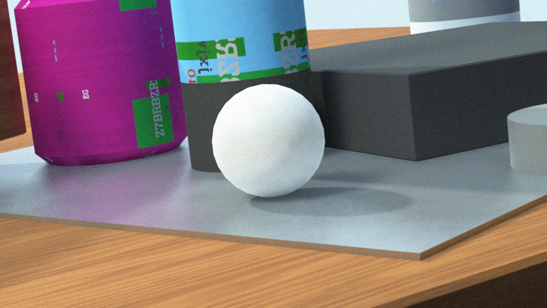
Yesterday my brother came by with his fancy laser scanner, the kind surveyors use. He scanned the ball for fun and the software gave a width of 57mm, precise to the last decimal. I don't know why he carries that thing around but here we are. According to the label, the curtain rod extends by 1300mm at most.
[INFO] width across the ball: 57mm.
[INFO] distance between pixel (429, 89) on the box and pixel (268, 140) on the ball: 127mm.
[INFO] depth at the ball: 550mm.
